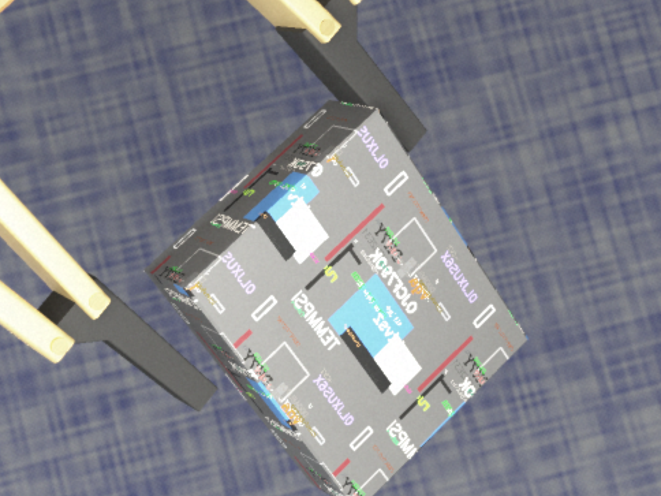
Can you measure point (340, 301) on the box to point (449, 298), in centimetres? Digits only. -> 3.7
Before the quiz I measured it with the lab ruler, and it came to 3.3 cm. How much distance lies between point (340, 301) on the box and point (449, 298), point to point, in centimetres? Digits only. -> 3.3
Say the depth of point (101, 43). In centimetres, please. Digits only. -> 69.9
